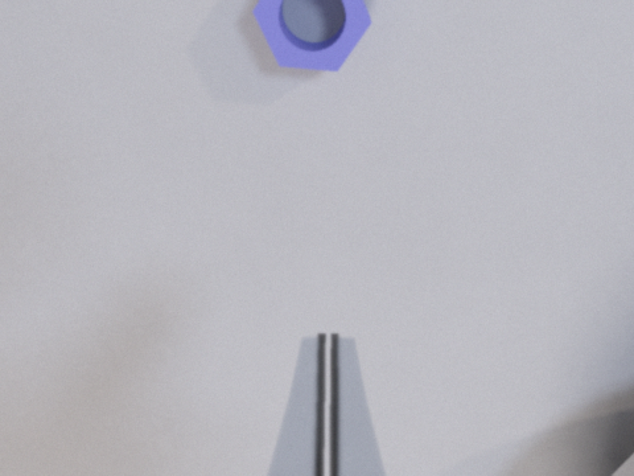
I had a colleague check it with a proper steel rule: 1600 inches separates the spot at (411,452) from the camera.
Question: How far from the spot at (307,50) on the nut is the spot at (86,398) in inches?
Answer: 5.4 inches

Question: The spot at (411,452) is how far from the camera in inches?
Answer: I think there's been a mix-up: it looks like 10.3 inches, not 1600 inches.

